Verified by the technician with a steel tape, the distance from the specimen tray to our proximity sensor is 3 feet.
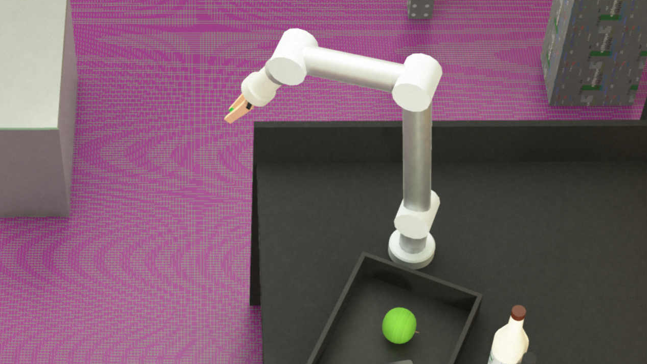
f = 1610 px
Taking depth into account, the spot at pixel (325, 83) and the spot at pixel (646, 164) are 4 feet apart.
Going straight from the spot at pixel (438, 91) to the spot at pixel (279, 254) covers 5 feet.
